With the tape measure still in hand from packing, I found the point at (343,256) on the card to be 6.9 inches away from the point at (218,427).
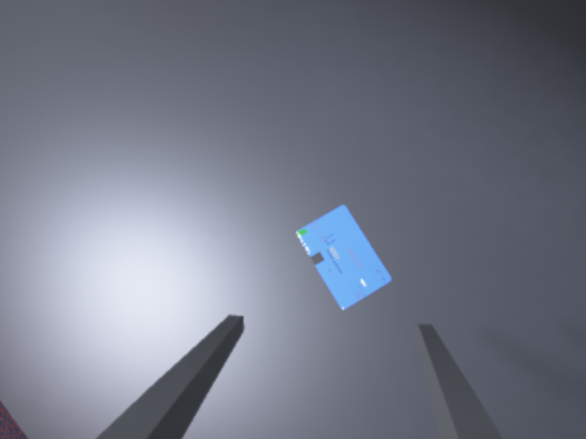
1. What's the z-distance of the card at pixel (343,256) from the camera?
About 10.8 inches.
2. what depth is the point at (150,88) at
About 13.7 inches.
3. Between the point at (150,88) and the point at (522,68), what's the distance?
About 15.7 inches.
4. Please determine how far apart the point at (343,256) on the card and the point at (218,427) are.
6.9 inches.
